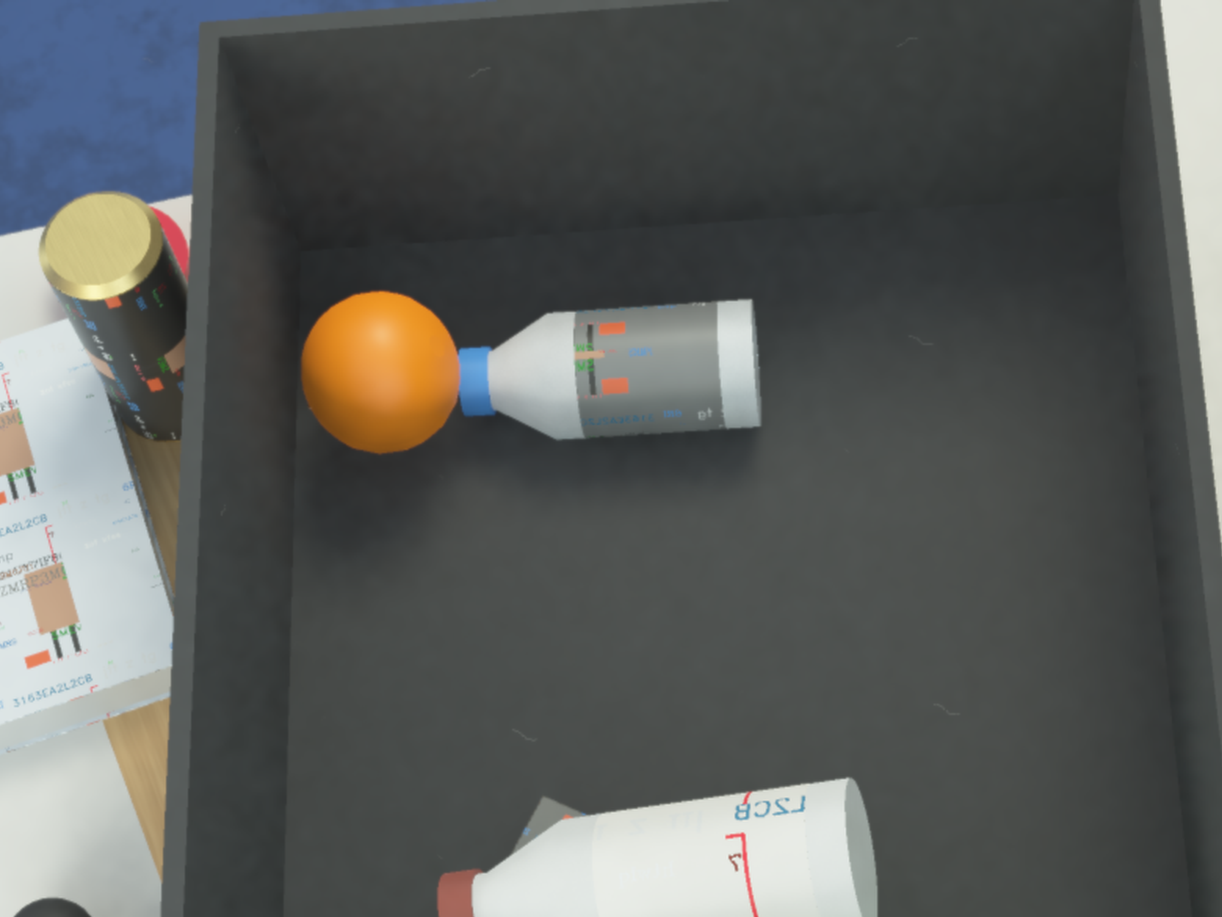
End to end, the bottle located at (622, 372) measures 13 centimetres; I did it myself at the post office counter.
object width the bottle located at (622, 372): 5 centimetres
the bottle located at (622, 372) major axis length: 13 centimetres
